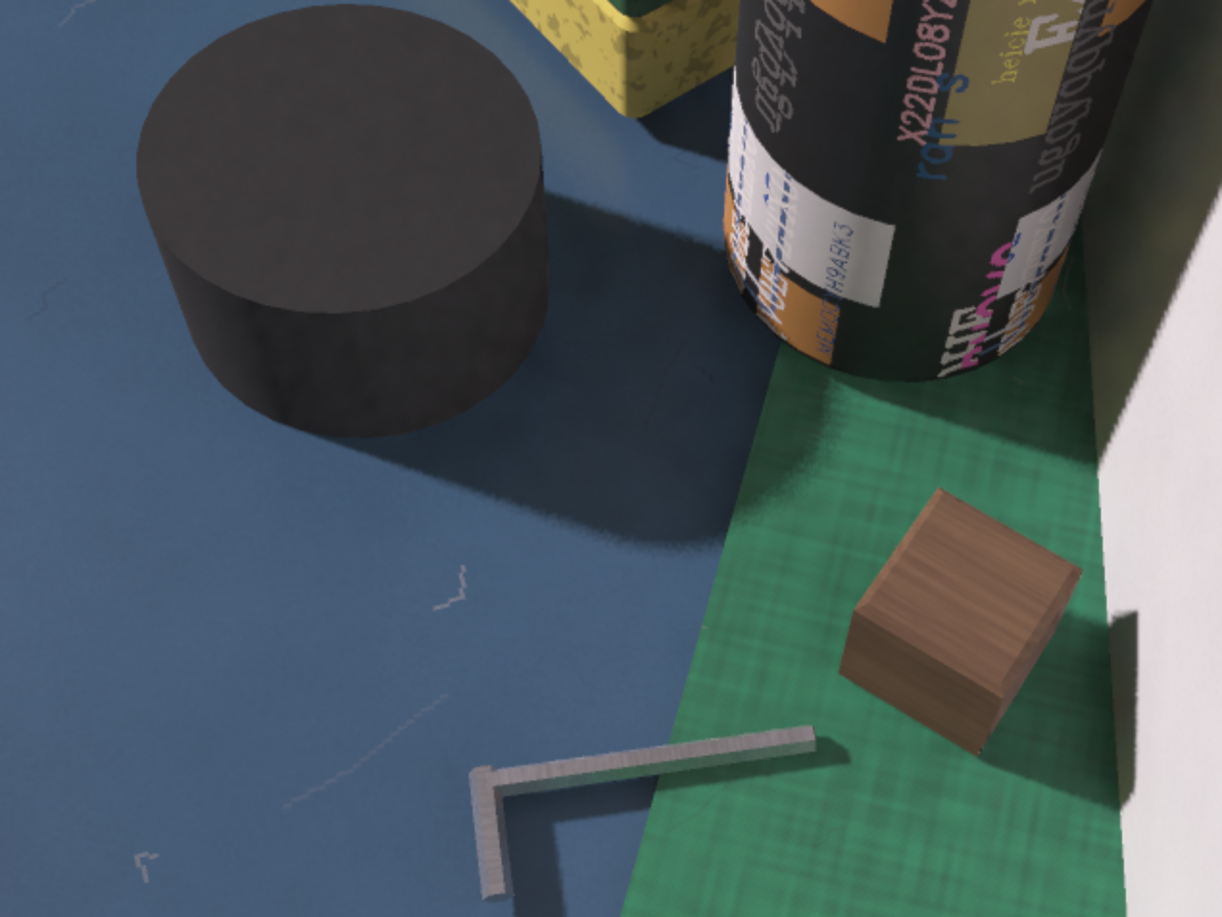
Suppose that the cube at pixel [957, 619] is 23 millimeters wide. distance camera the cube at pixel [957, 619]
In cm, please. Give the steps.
True size ≈ 2.3 cm (given)
Endpoints: (880, 573), (1033, 665)
Size in the image = sqrt((1033 - 880)^2 + (665 - 573)^2) = 179 px
Focal length ≈ 1820 px
Depth = focal length * true size / size in the image = 1820 * 2.3 / 179 = 23.4 cm
